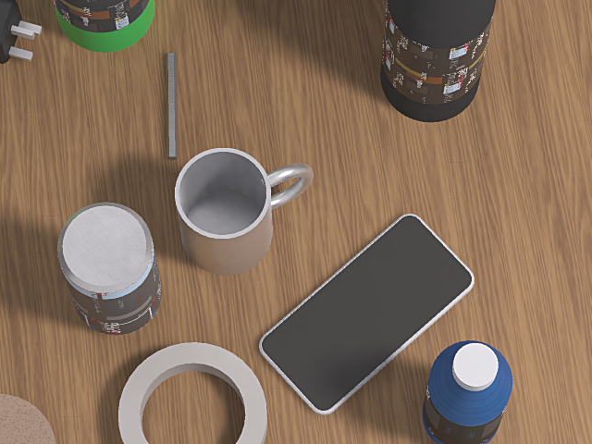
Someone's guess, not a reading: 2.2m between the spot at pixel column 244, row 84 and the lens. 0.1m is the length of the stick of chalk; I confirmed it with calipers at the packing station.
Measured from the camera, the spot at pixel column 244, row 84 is 1.8m away.
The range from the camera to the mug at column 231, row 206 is 1.8m.
